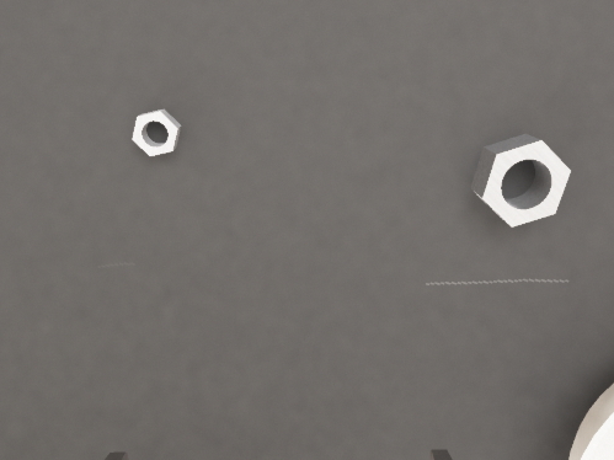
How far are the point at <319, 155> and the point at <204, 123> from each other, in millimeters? 39
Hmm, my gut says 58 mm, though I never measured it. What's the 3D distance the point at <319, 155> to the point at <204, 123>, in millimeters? 39
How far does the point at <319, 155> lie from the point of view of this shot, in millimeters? 196
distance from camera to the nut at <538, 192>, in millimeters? 195
